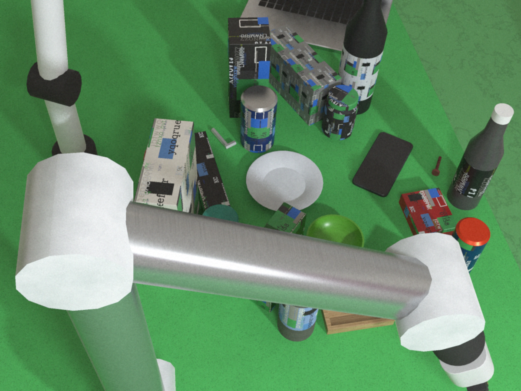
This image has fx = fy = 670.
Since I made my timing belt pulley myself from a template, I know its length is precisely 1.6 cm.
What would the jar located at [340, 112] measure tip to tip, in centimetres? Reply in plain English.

Around 10.6 cm long.

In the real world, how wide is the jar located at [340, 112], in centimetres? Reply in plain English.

The jar located at [340, 112]: about 6 cm.

